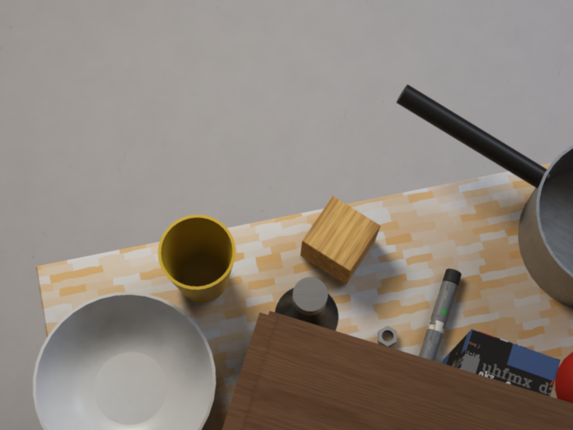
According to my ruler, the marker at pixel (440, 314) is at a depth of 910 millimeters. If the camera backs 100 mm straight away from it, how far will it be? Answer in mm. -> 1010 mm.
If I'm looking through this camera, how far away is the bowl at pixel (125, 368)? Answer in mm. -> Around 903 mm.
